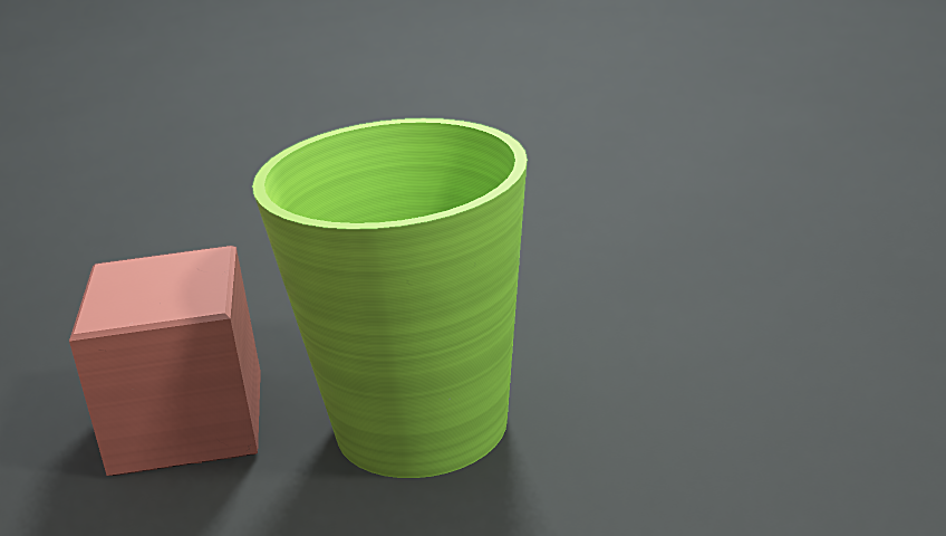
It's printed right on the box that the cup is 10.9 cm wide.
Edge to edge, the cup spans 10.9 cm.
